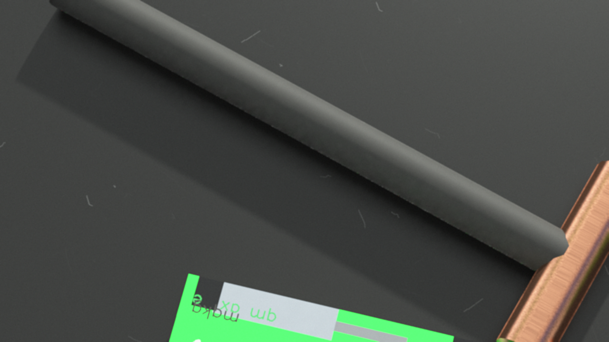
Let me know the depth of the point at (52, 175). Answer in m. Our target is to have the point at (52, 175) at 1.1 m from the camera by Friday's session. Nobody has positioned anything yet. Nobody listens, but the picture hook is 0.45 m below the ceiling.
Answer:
Around 0.856 m.
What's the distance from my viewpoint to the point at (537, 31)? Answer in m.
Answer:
Roughly 0.891 m.
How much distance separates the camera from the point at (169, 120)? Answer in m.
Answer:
Maybe 0.869 m.
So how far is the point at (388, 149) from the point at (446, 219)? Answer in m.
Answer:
Looks like 0.046 m.
